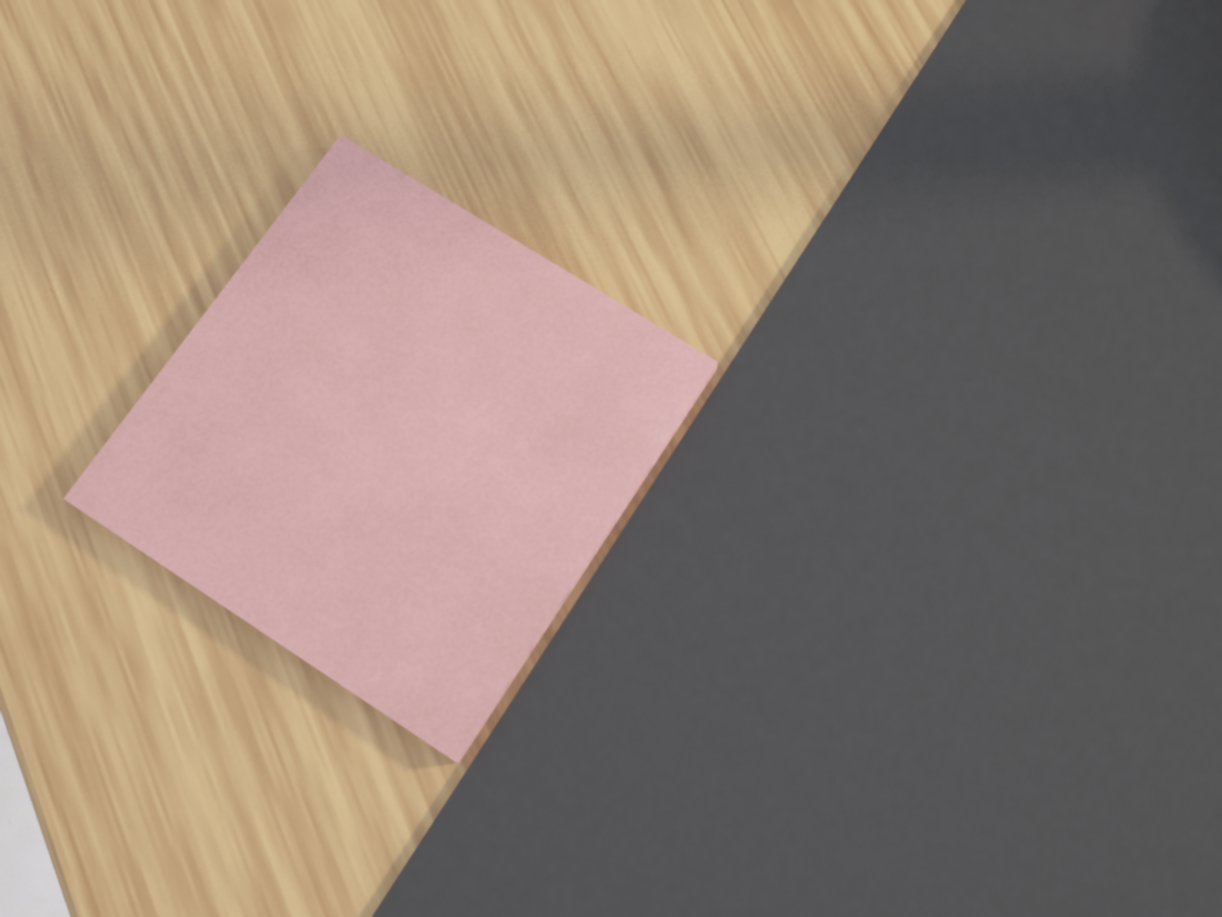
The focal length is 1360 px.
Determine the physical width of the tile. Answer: My estimate is 80 mm.
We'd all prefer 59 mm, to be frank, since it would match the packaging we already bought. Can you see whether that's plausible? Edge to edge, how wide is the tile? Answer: Something like 80 mm.
